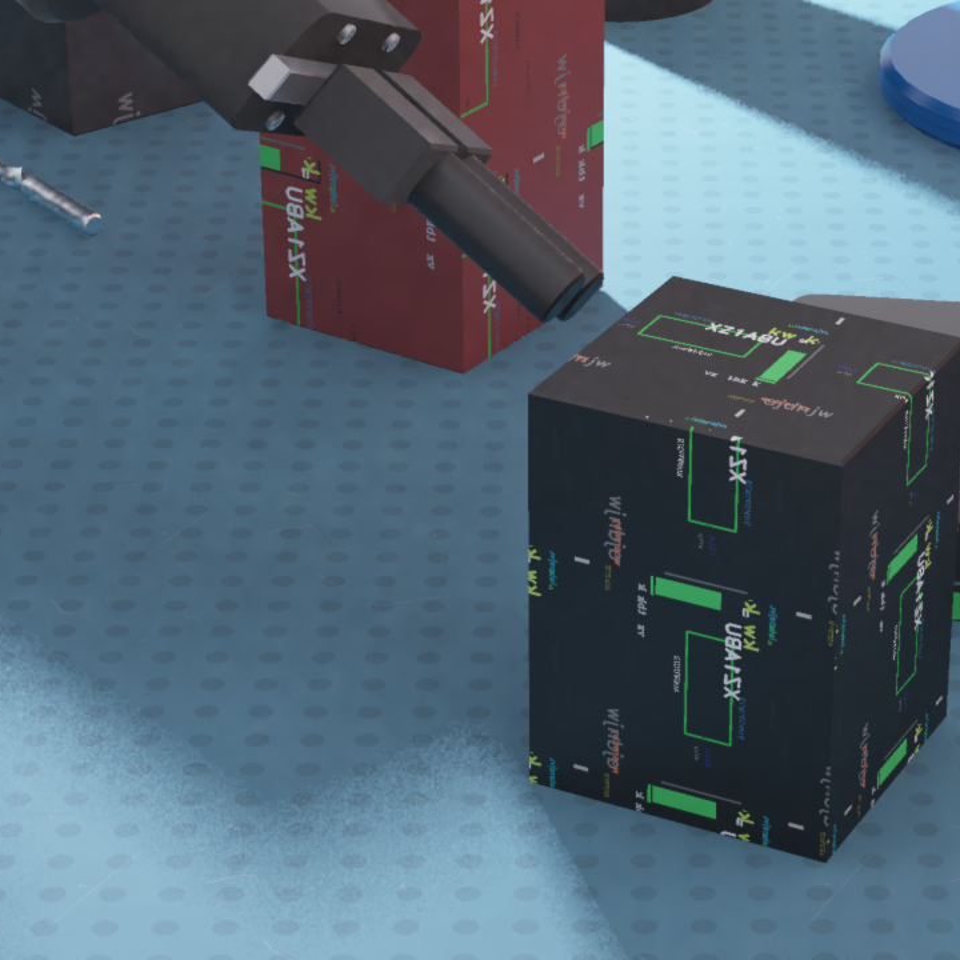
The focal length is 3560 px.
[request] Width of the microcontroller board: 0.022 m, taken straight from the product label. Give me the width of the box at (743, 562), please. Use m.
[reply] 0.1 m
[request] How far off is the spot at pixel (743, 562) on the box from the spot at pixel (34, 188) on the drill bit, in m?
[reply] 0.413 m
